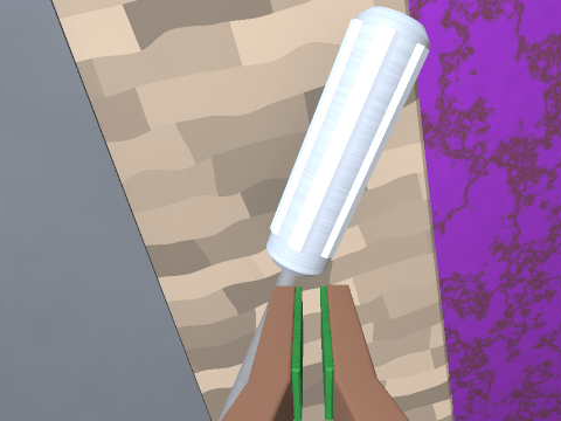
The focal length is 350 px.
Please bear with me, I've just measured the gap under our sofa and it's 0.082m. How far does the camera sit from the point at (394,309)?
Approx. 0.145m.
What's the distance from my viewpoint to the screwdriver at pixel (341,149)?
Approx. 0.095m.
